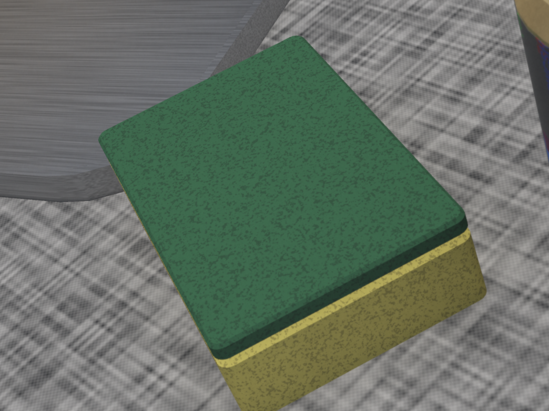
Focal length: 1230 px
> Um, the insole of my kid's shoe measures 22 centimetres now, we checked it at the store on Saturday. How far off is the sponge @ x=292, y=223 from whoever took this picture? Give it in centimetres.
32.7 cm
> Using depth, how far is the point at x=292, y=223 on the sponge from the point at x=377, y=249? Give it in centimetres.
2.8 cm
